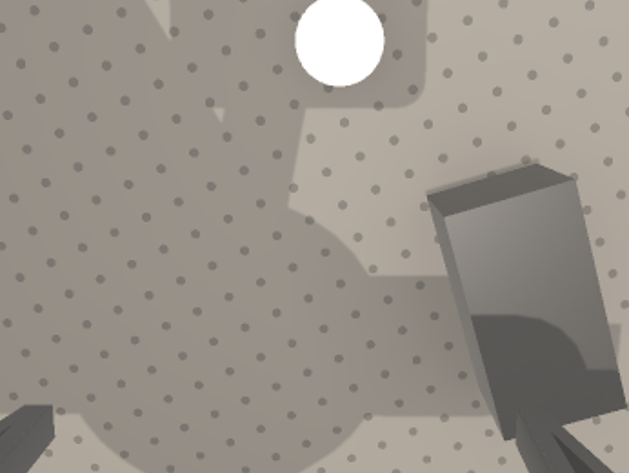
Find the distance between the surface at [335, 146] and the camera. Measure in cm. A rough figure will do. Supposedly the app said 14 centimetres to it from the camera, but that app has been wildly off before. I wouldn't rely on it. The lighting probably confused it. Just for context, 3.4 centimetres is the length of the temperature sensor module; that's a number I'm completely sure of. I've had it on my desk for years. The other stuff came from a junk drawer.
about 16 centimetres
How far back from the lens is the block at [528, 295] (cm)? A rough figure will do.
about 14 centimetres
